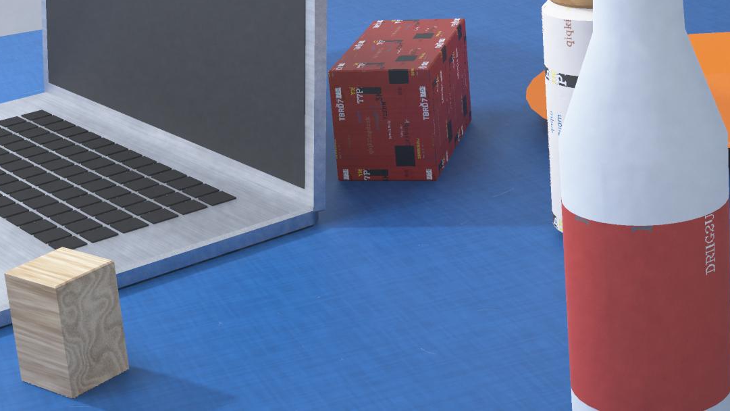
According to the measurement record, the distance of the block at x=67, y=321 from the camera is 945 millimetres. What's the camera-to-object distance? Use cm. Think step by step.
Distance ≈ 94.5 cm (given)
There's nothing to calculate: the depth is 94.5 cm.
